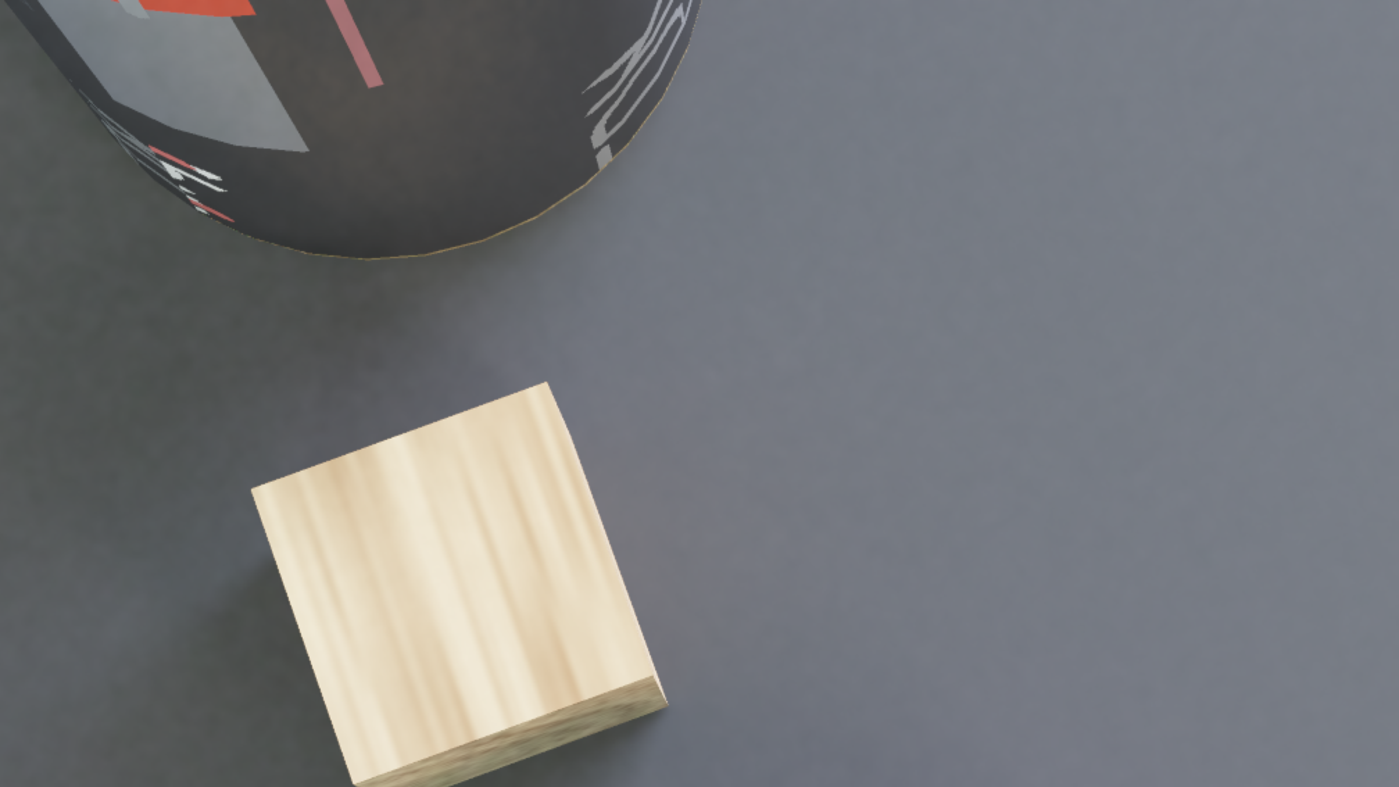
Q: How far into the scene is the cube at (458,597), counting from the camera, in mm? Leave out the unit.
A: 315
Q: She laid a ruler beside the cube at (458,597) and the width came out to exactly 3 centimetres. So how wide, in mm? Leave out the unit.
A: 30
